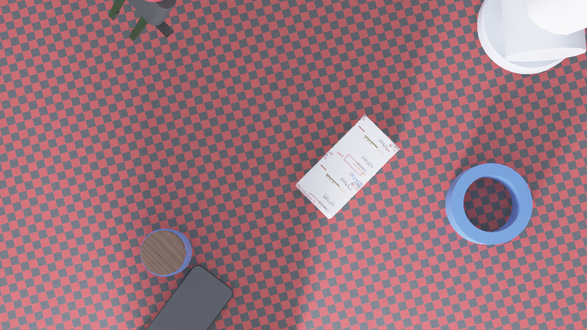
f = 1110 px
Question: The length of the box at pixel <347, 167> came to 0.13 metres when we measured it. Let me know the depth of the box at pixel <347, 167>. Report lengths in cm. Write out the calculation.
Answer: Real size: about 13.0 cm (your figure)
Edges: (312, 202), (382, 132)
Size in the image = sqrt((382 - 312)^2 + (202 - 132)^2) = 99 px
Distance = focal length * real size / size in the image = 1110 * 13.0 / 99 = 145.8 cm
